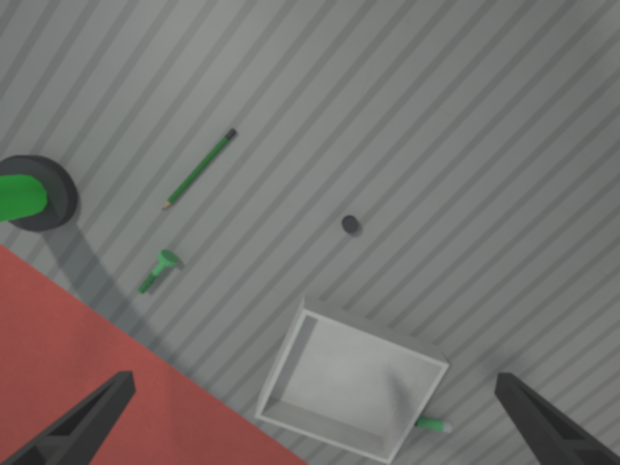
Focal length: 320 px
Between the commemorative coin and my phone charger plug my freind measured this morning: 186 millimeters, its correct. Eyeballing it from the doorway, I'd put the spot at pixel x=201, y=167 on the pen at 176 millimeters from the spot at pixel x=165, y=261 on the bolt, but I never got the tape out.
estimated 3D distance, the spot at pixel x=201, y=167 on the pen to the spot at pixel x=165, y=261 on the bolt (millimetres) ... 120
